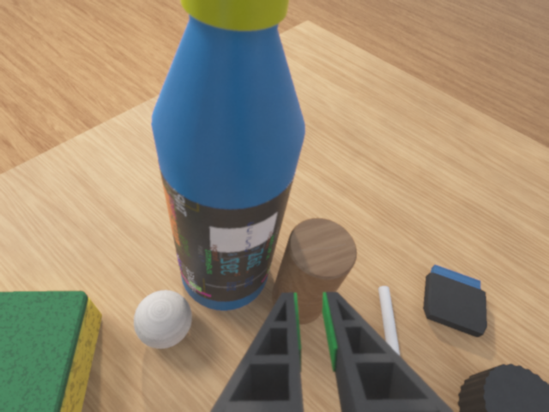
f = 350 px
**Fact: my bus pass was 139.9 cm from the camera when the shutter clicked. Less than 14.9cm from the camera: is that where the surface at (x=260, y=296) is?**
no

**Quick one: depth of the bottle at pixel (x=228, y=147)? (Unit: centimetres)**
roughly 11.1cm

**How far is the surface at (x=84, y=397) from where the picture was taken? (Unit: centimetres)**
roughly 18.1cm

